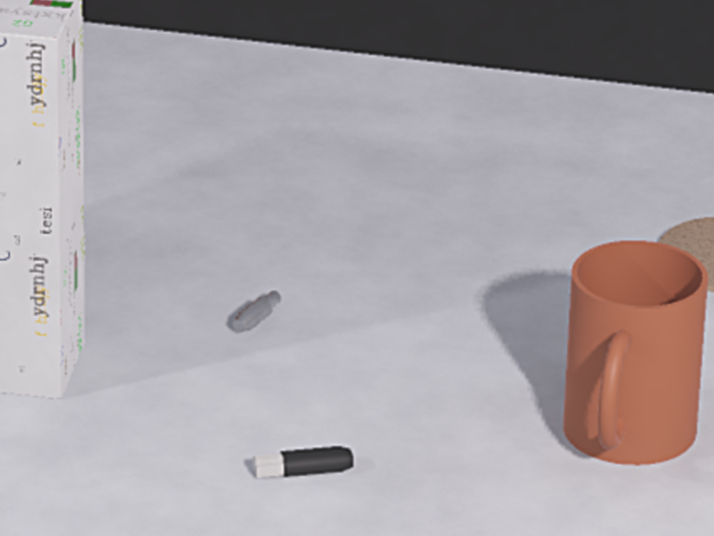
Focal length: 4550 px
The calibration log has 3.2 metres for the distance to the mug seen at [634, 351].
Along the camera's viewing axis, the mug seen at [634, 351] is 3.2 metres out.
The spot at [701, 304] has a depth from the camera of 3.2 metres.
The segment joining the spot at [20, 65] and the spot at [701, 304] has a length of 0.5 metres.
